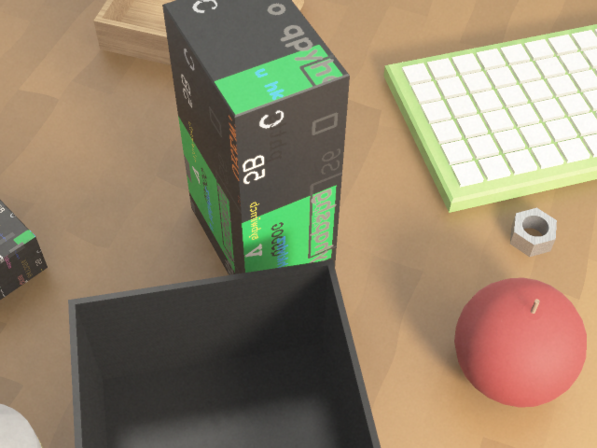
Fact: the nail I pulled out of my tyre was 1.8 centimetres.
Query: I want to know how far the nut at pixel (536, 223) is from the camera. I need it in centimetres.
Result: 57.4
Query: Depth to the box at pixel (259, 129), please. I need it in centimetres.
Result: 42
